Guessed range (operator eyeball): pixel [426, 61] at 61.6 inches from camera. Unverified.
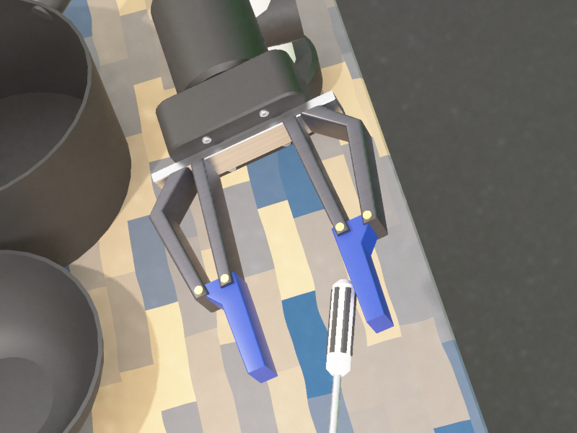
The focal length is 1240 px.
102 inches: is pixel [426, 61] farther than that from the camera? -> Nope
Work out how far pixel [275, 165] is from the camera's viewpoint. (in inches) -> About 38 inches
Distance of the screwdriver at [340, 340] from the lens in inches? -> About 23.9 inches
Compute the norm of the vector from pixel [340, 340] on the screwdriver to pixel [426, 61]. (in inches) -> About 50.3 inches
